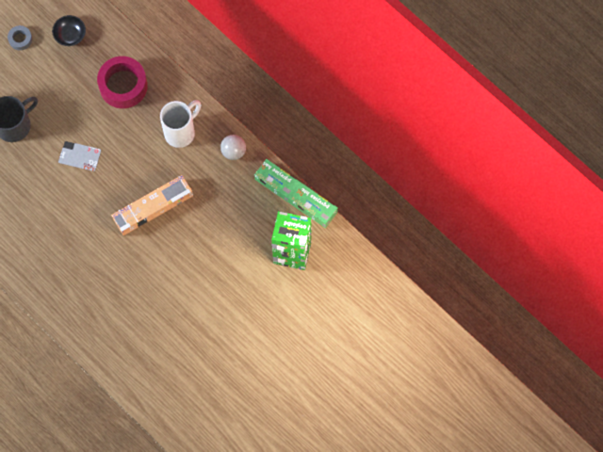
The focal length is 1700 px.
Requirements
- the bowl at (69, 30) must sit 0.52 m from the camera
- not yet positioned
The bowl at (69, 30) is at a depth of 3.94 m.
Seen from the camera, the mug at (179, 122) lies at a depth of 3.87 m.
